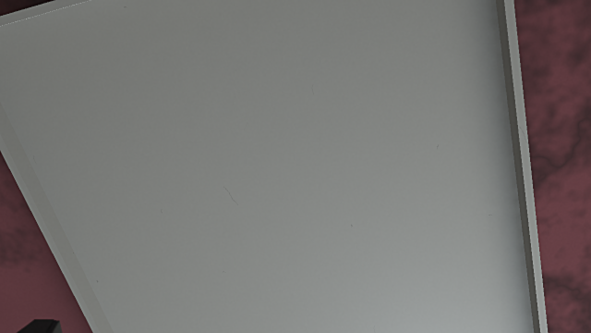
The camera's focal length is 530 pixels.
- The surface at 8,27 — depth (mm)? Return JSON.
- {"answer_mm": 199}
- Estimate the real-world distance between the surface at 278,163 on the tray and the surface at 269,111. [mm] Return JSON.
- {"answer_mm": 22}
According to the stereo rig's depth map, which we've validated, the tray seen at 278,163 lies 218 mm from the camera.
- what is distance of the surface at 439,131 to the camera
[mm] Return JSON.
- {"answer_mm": 211}
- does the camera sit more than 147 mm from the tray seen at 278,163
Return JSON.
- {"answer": true}
